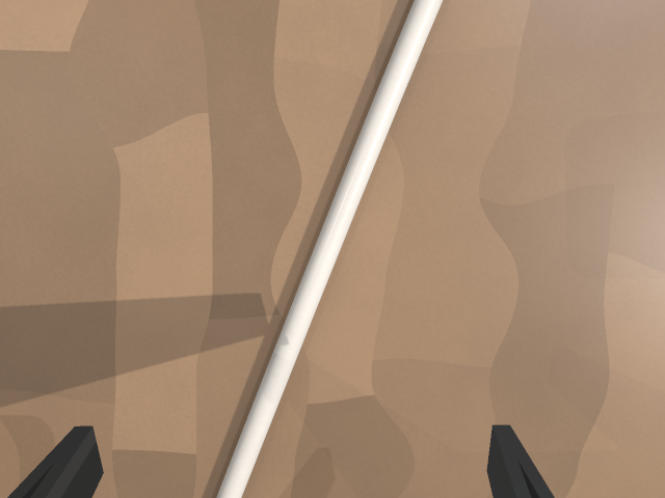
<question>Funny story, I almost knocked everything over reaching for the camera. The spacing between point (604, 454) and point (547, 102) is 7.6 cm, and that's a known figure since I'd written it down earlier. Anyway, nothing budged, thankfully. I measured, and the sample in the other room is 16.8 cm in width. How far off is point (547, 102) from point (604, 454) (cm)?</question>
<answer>7.6 cm.</answer>
